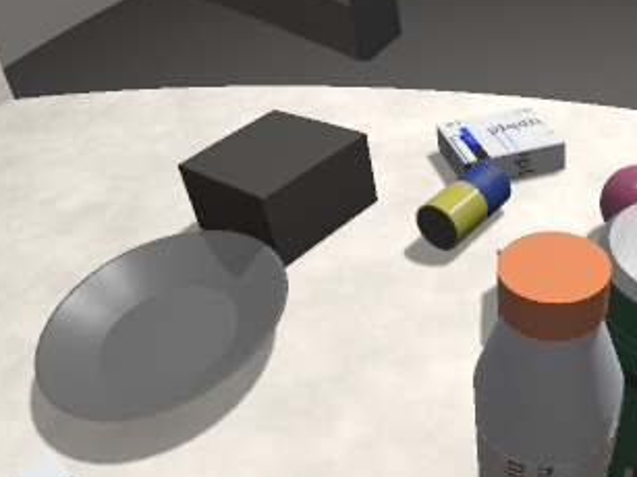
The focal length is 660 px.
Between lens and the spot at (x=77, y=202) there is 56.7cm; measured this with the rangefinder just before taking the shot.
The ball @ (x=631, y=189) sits 34.4cm from the camera.
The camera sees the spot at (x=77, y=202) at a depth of 56.7cm.
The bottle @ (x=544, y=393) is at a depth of 16cm.
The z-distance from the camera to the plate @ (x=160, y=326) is 39cm.
